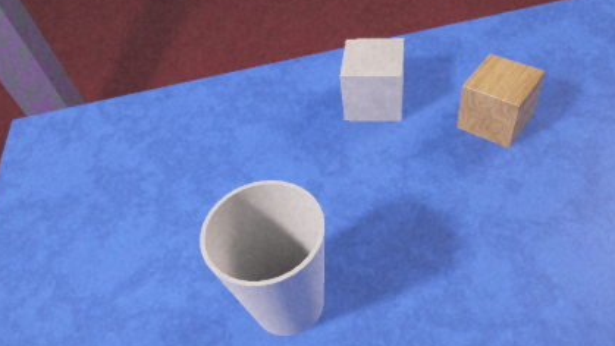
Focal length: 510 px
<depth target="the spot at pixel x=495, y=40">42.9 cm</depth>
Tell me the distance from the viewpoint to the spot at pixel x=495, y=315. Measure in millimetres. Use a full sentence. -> The distance between the lens and the spot at pixel x=495, y=315 is 275 mm.
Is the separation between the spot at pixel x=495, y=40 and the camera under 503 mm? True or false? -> True
